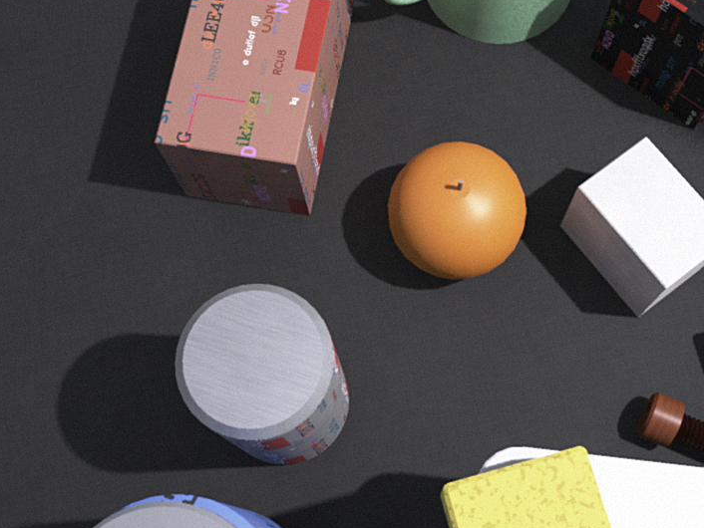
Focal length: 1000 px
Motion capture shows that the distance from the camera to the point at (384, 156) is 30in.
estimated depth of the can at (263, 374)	22in
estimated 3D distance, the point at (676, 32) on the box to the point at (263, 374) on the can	14in
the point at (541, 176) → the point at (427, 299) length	5in
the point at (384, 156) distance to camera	30in
